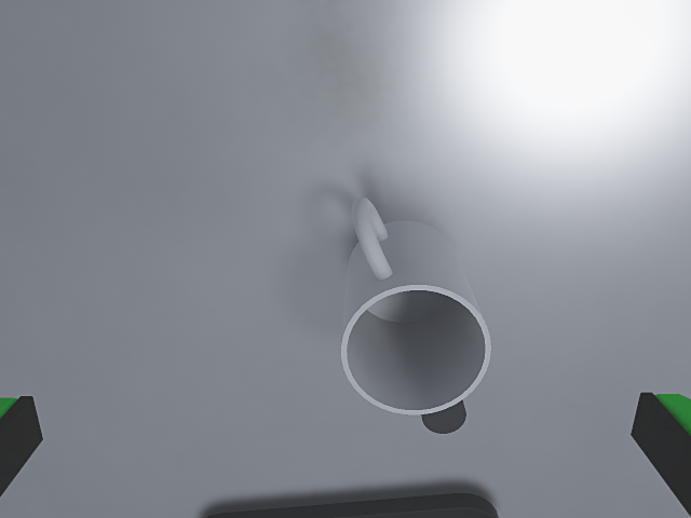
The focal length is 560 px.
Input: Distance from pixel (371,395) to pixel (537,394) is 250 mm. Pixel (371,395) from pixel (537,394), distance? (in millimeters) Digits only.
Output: 250
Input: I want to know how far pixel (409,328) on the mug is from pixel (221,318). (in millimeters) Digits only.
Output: 190
